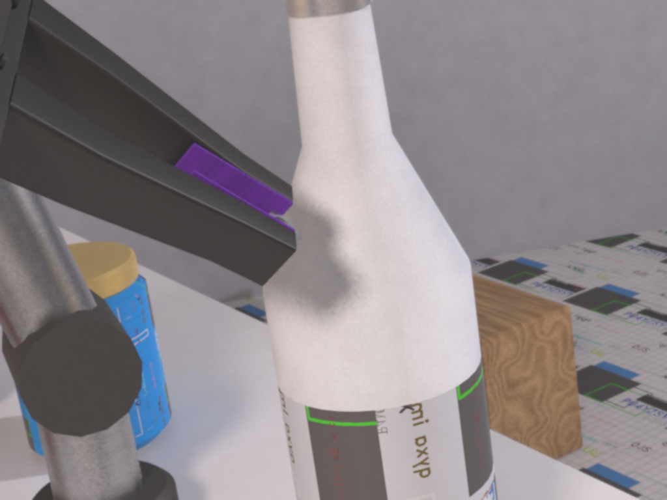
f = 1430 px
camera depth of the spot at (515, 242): 3.447 meters
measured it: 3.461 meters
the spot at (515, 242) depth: 3.461 meters
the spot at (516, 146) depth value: 3.387 meters
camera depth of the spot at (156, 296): 1.092 meters
